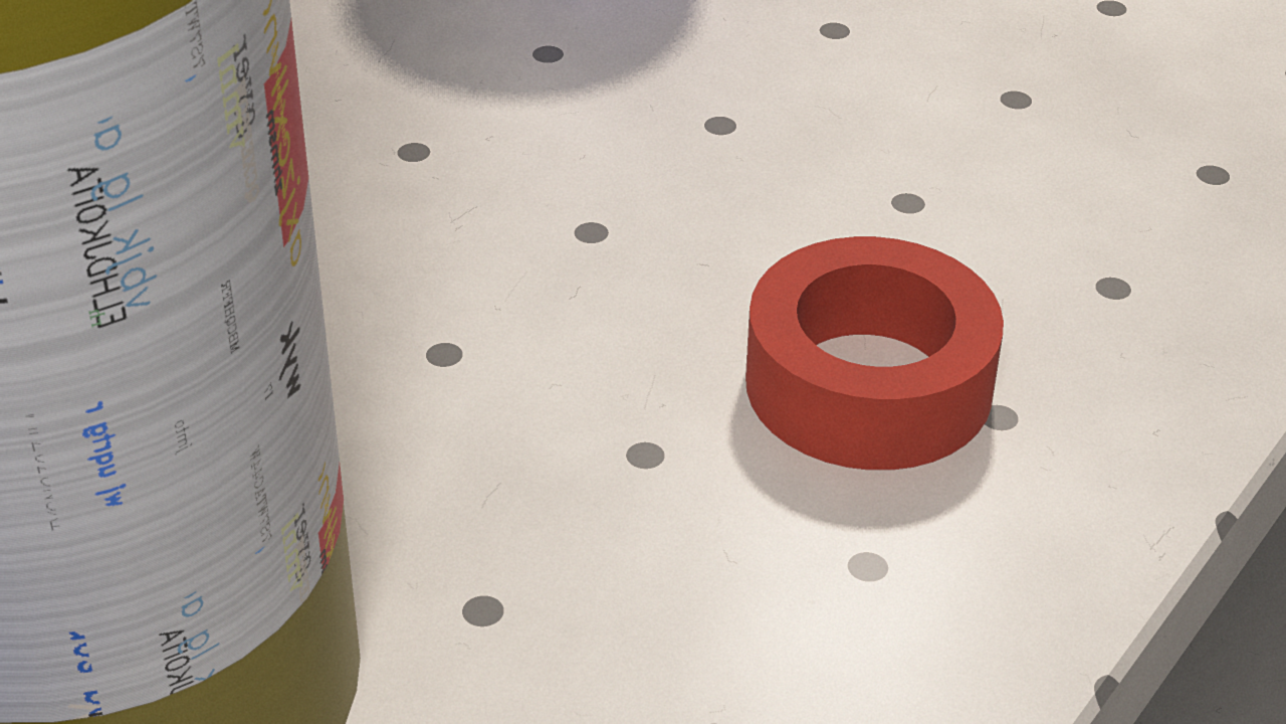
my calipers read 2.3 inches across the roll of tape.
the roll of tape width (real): 2.3 inches
